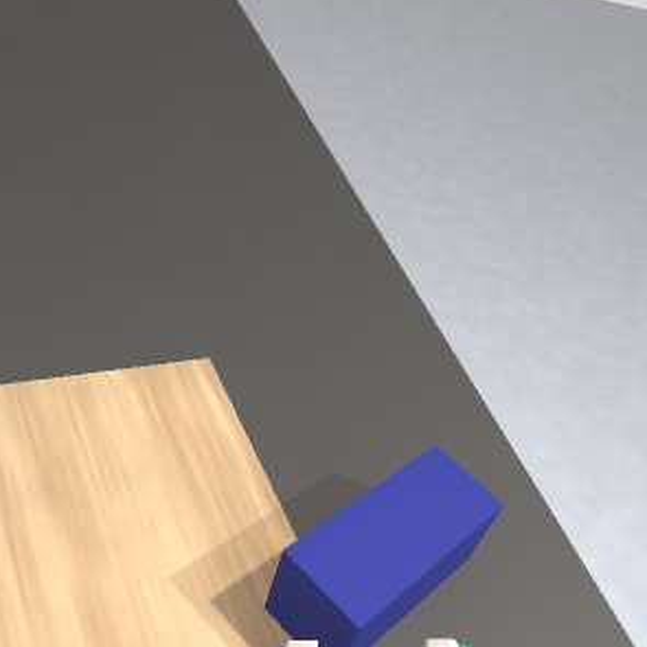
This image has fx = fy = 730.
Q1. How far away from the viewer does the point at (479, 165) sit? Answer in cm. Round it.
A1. 266 cm

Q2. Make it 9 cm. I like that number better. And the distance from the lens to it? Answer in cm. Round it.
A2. 266 cm

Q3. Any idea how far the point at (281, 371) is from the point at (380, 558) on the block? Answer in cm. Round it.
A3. 13 cm

